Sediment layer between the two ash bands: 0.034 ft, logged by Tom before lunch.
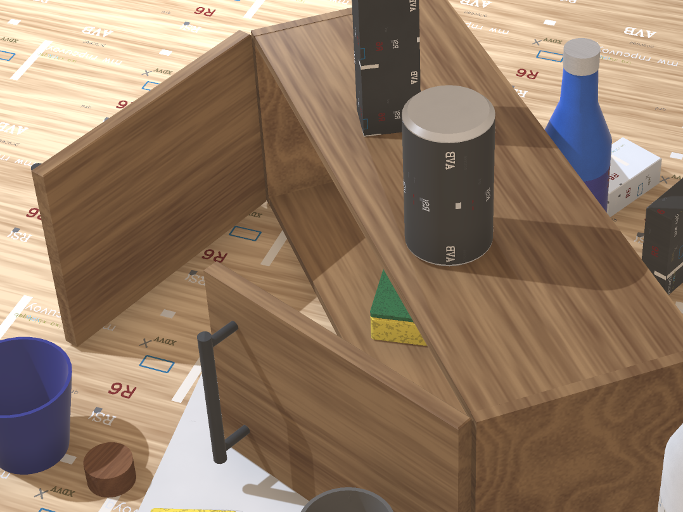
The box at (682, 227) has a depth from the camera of 4.9 ft.
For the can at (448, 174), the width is 0.2 ft.
